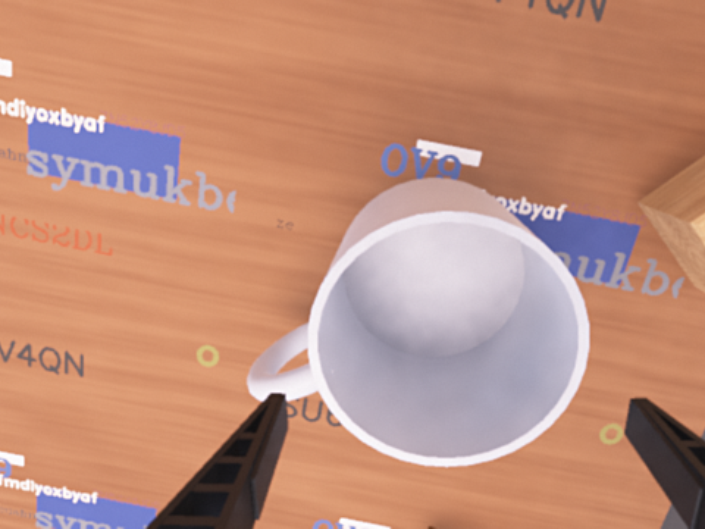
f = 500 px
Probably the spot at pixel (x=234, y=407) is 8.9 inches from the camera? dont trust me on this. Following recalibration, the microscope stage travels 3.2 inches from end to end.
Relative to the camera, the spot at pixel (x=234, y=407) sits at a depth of 10.3 inches.
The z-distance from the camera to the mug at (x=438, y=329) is 9.2 inches.
